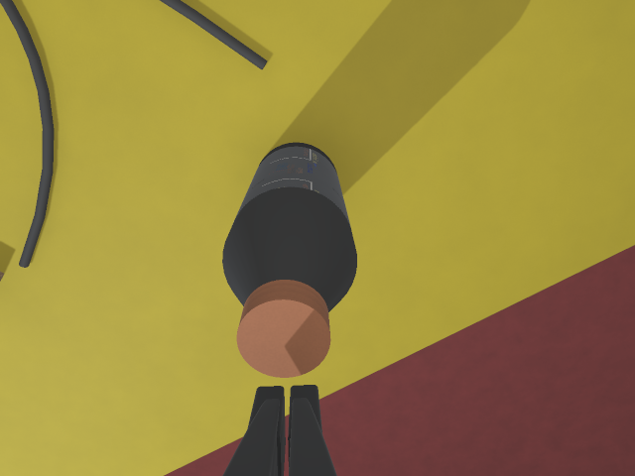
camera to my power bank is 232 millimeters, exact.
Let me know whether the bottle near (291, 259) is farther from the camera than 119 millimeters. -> Yes
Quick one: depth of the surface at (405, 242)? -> 328 millimeters
